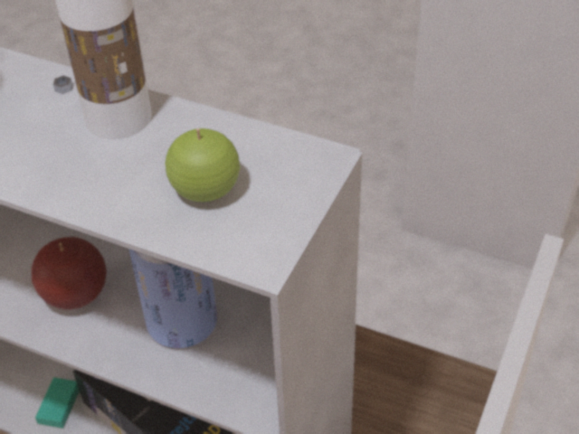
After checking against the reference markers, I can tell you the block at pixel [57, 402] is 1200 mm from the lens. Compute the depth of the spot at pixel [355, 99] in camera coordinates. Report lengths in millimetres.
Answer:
About 3072 mm
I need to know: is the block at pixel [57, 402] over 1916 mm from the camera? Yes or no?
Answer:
No
